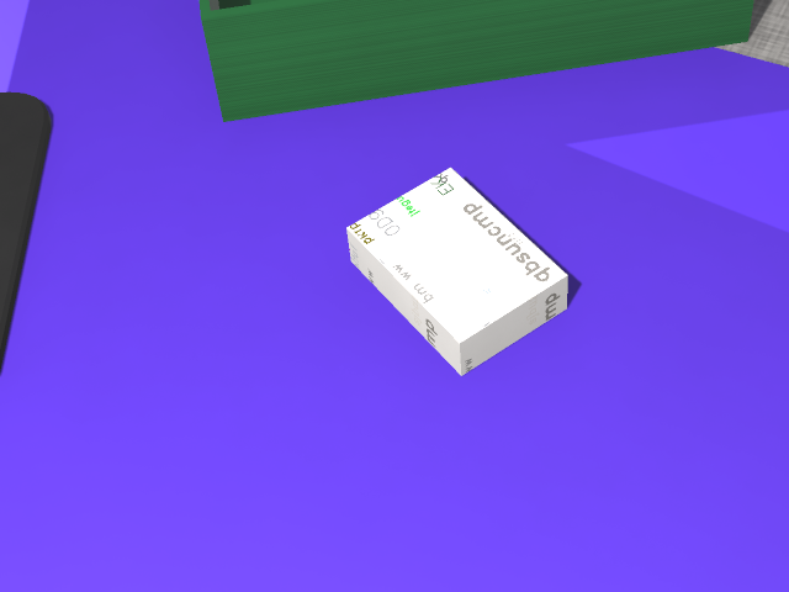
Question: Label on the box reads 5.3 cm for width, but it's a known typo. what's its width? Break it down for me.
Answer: Depth ≈ 74.7 cm
Endpoints: (393, 199), (523, 335)
Span in pixels = √((523 - 393)² + (335 - 199)²) = 188 px
Focal length ≈ 1510 px
Real span = depth · span in pixels / focal length = 74.7 · 188 / 1510 = 9.3 cm
